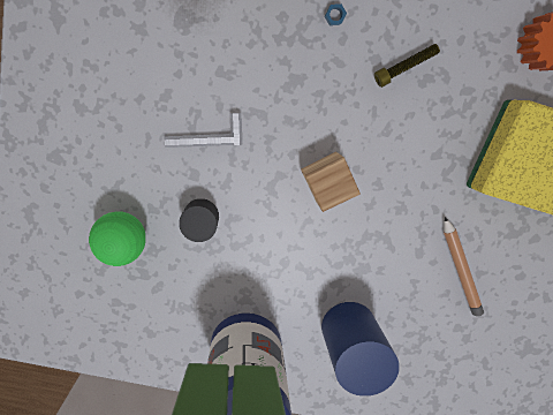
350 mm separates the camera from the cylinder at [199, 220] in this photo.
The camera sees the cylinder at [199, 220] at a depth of 350 mm.
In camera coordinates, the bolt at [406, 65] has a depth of 343 mm.
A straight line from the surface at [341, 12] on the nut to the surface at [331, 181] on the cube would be 138 mm long.
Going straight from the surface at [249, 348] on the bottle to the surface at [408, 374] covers 192 mm.
